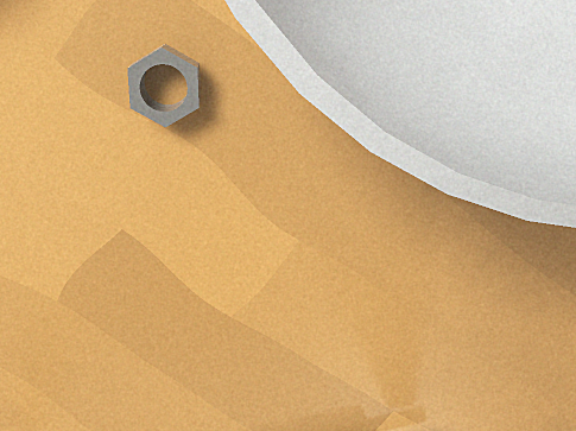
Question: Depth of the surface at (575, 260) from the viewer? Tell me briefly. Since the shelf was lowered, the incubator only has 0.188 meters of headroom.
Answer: The camera is 0.149 meters from the surface at (575, 260).

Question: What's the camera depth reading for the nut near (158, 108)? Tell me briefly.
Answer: About 0.125 meters from the camera.

